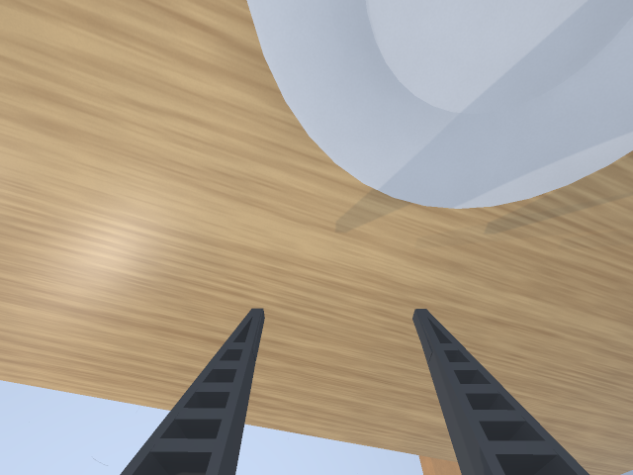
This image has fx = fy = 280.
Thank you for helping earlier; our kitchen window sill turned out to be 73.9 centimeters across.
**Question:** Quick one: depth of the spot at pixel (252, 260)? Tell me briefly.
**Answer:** In camera coordinates, the spot at pixel (252, 260) has a depth of 16.2 centimeters.

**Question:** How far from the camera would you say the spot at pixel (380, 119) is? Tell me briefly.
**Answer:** The depth of the spot at pixel (380, 119) is 11 centimeters.

